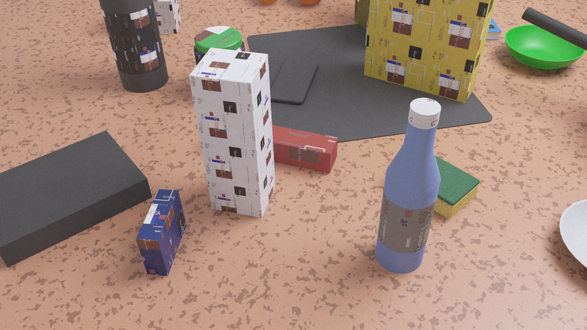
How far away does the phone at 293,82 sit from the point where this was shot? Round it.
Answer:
96 centimeters
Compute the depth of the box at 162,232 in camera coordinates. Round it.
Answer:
62 centimeters
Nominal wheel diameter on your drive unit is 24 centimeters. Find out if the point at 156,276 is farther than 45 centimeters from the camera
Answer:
yes
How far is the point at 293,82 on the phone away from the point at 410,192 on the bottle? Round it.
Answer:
46 centimeters
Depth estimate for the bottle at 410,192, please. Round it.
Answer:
56 centimeters
